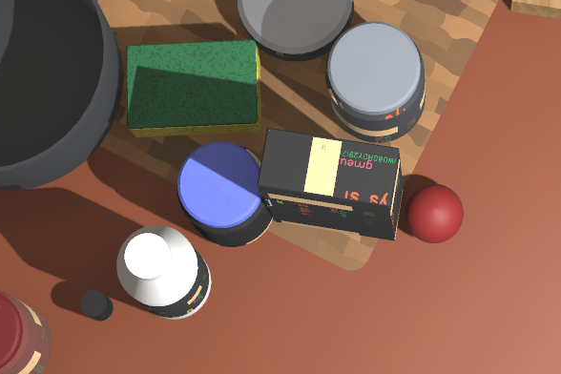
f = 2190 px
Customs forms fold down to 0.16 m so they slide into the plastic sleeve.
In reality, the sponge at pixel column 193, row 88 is 0.07 m wide.
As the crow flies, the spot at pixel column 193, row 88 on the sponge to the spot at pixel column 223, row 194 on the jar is 0.11 m.
